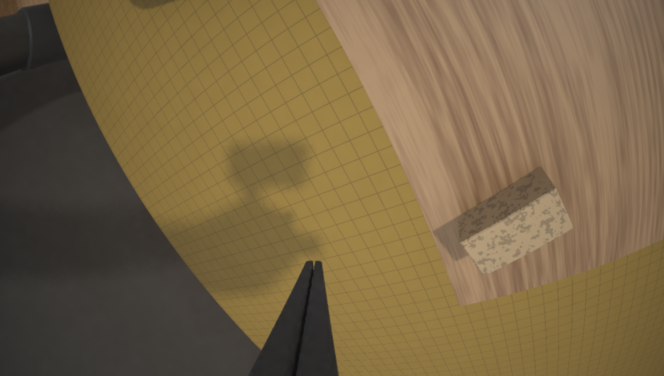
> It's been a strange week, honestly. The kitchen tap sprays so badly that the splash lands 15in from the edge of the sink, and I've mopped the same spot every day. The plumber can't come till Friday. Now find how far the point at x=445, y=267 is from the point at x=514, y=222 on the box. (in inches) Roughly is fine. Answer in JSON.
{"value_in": 3}
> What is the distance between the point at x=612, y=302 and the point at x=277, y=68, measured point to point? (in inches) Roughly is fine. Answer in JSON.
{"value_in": 13}
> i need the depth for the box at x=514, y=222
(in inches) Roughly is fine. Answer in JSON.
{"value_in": 6}
